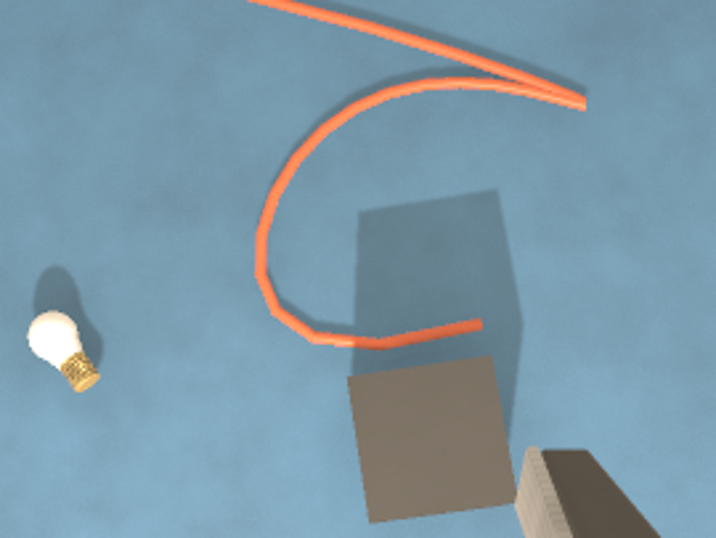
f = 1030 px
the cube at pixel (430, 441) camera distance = 0.347 meters
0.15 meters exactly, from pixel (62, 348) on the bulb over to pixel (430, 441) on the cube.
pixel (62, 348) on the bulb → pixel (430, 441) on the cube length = 0.15 meters
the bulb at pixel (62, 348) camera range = 0.393 meters
